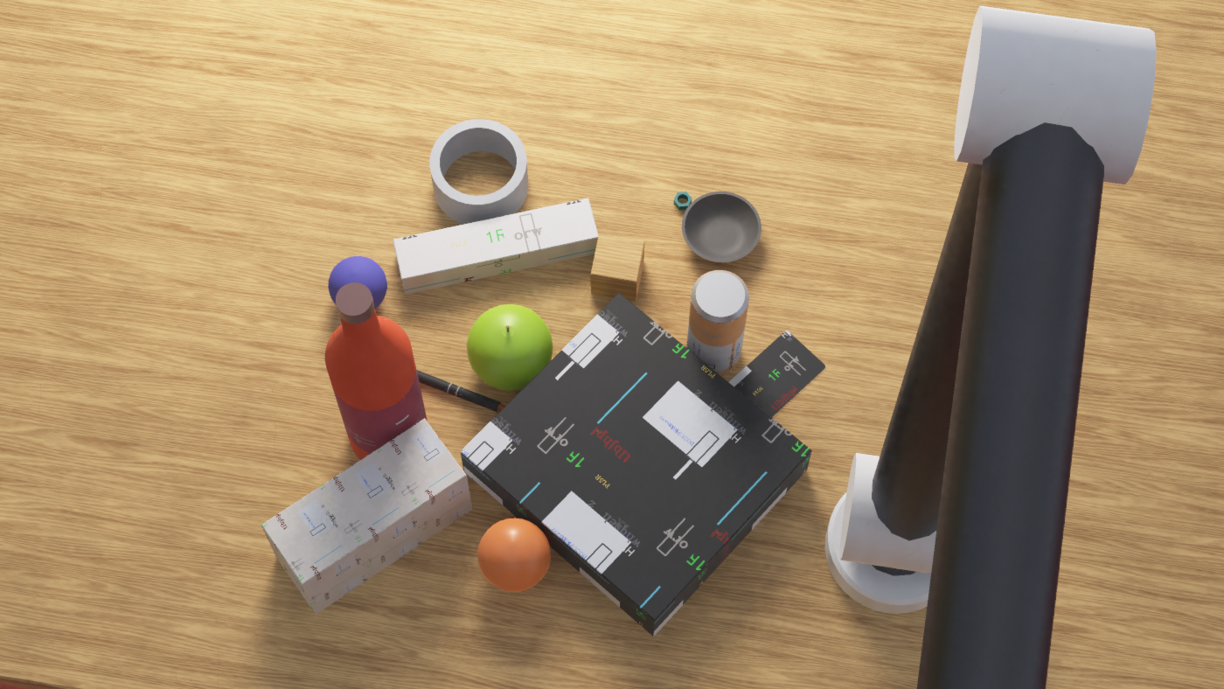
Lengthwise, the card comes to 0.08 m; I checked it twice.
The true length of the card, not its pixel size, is 0.08 m.
